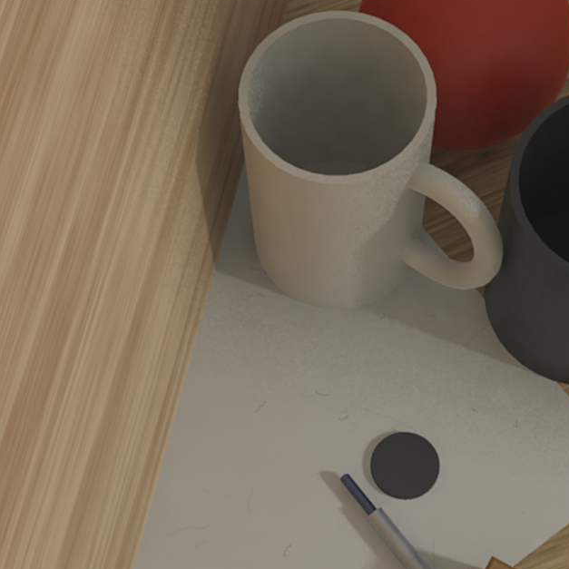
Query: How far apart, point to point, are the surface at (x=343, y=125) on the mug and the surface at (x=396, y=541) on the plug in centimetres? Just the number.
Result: 15.8
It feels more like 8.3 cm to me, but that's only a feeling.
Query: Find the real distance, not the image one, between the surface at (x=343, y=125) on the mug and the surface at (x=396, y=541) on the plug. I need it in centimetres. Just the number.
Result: 15.8
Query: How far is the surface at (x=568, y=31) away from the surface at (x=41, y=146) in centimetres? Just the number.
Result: 29.2
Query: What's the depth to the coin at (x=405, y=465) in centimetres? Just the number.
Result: 57.1
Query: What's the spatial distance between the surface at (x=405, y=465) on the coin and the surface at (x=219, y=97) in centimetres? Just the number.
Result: 15.1
